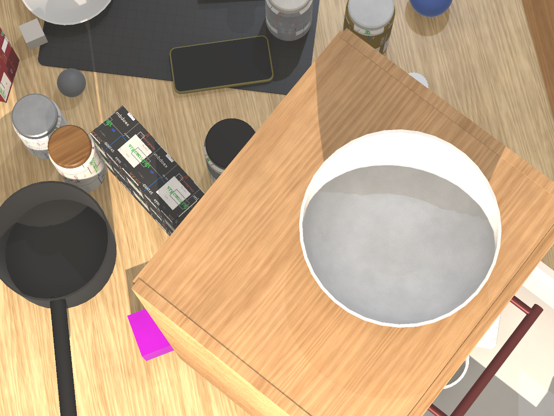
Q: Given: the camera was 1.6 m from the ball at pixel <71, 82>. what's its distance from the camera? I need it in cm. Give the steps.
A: Depth = 160.0 cm (your figure)
Answer: 160.0 cm
